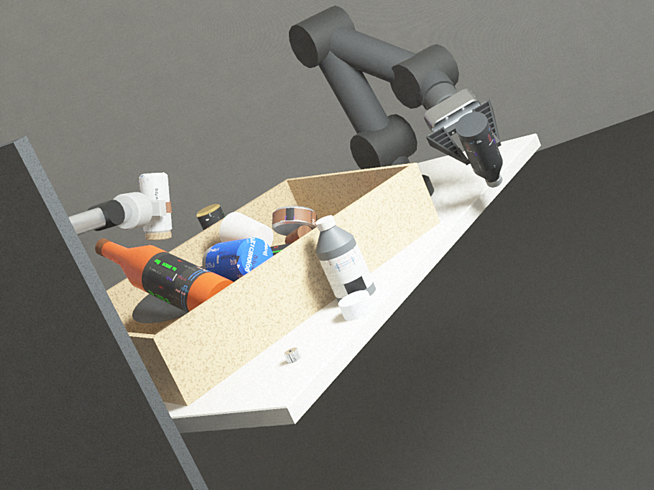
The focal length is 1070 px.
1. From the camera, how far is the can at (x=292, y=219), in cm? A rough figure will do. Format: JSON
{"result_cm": 198}
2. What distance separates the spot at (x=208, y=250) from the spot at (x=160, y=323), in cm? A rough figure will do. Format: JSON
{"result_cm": 25}
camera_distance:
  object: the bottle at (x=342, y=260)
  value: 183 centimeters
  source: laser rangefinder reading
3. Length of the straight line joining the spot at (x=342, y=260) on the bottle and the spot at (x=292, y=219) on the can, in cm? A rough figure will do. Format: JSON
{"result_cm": 32}
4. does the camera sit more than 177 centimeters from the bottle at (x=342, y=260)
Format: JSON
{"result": true}
